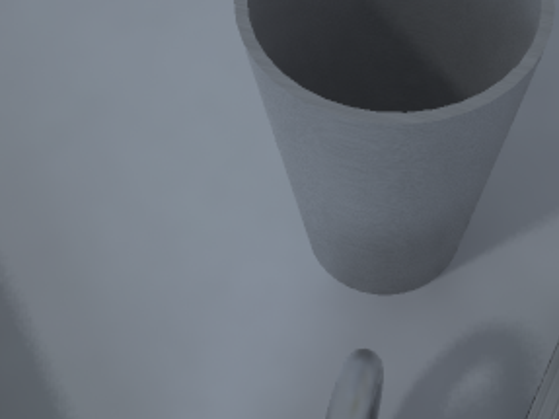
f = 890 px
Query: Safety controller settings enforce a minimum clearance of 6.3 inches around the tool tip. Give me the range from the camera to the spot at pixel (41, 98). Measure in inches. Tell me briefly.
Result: The distance from the camera to the spot at pixel (41, 98) is 13.2 inches.
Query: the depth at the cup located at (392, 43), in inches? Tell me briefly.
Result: In camera coordinates, the cup located at (392, 43) has a depth of 10.3 inches.
